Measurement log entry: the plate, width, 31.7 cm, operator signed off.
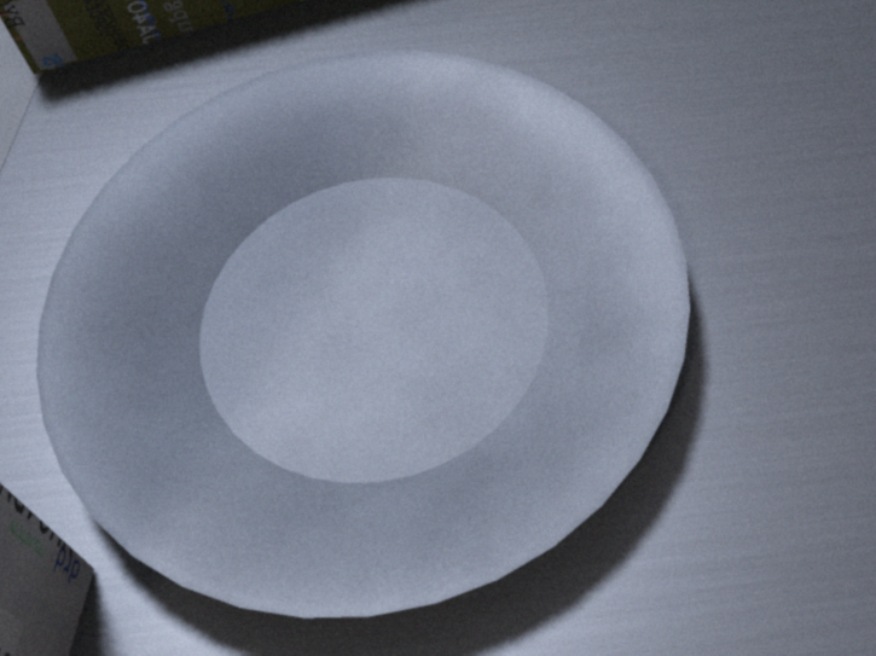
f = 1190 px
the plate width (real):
31.7 cm
